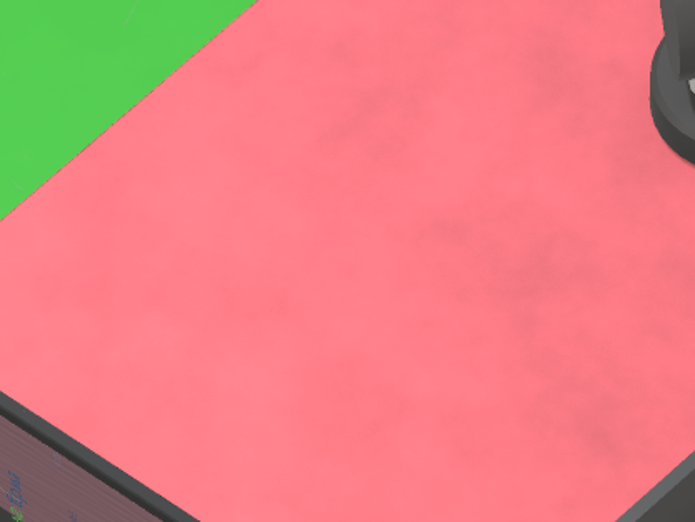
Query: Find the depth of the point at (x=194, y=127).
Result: ~4.38 meters
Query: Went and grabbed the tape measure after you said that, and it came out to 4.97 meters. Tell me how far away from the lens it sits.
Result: 4.97 meters
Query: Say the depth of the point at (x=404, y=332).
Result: ~4.88 meters
